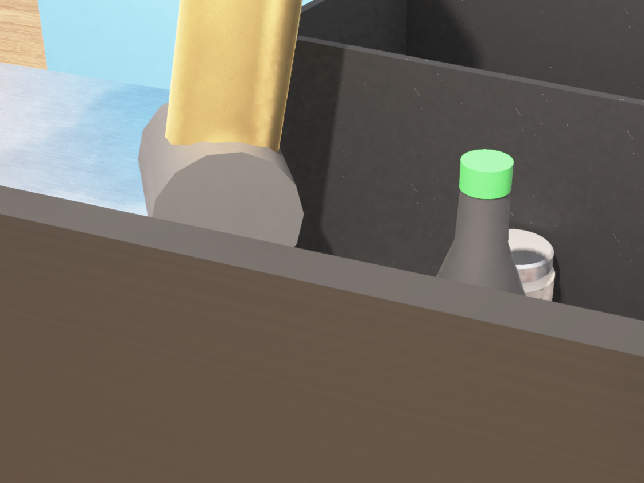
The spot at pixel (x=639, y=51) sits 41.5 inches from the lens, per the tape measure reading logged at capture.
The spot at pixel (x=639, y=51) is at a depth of 41.5 inches.
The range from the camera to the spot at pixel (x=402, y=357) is 16.2 inches.
